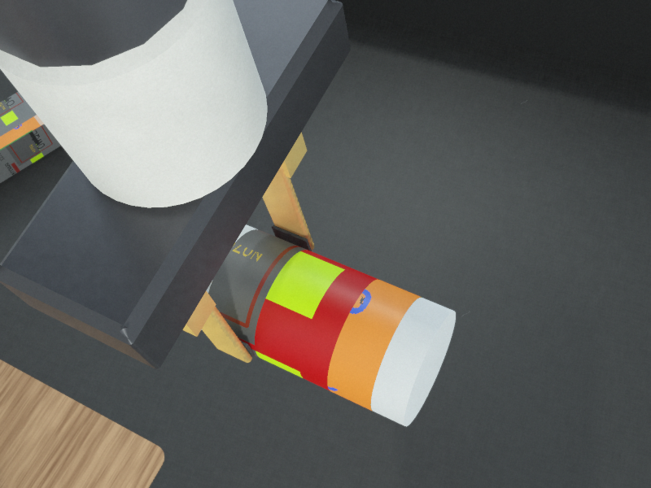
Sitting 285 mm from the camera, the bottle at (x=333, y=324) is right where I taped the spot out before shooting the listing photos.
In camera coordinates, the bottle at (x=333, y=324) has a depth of 285 mm.
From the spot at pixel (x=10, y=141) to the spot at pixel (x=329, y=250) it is 237 mm.
